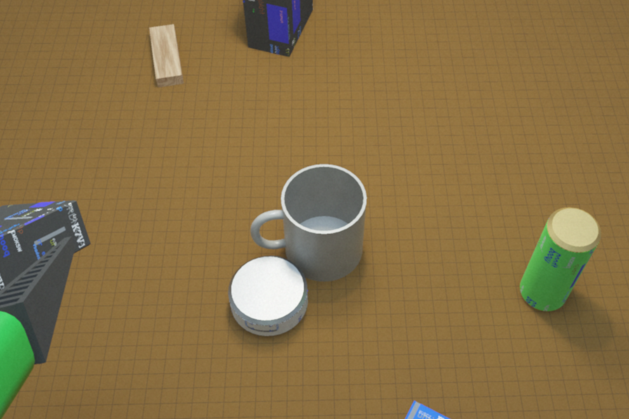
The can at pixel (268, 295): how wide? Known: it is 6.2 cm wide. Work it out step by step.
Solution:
Physical size = 6.2 cm (given)
No estimate is needed, so the answer is 6.2 cm.
